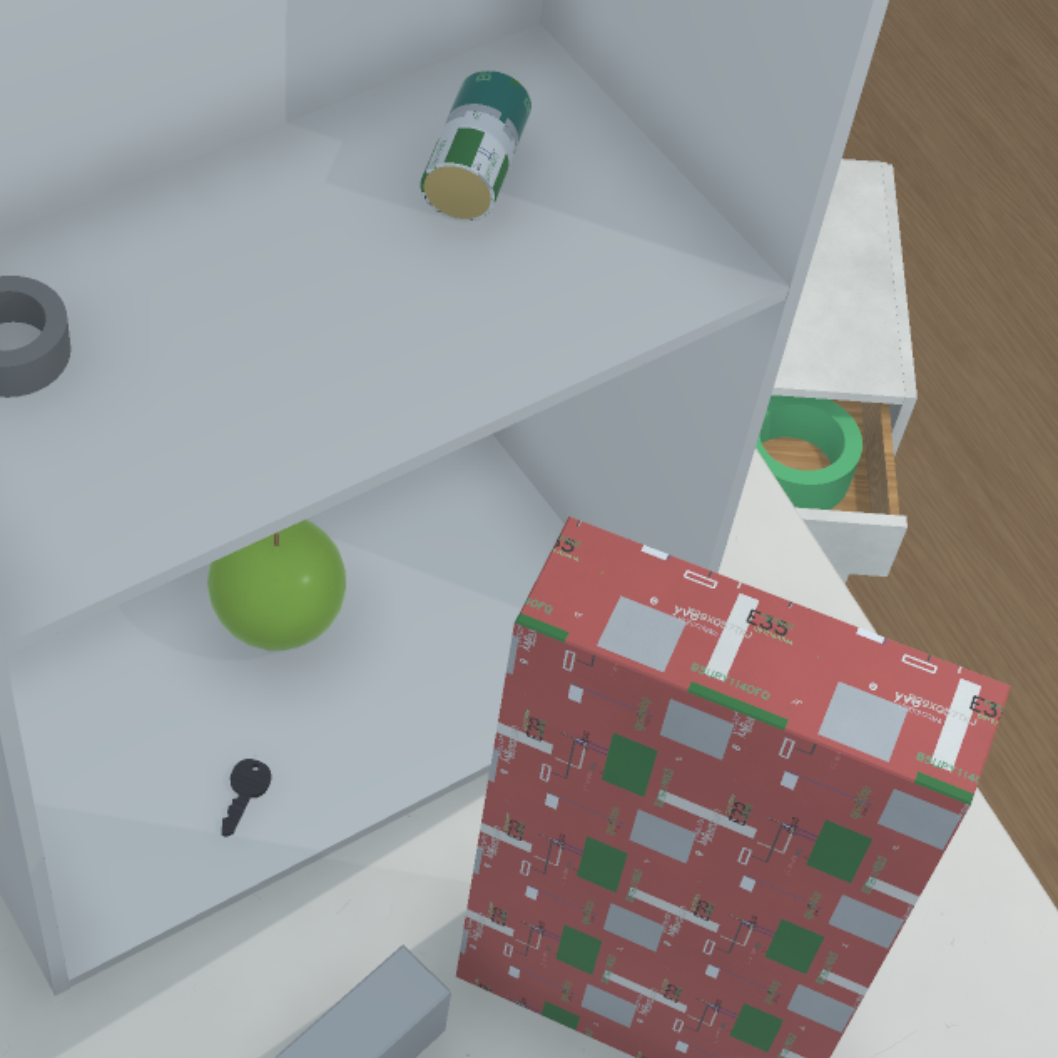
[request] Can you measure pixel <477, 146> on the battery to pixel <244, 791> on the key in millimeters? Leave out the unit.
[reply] 369
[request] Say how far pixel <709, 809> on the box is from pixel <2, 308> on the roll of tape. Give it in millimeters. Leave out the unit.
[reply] 349
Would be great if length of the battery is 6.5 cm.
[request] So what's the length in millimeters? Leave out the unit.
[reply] 69
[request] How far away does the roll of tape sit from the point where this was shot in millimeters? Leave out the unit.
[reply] 867
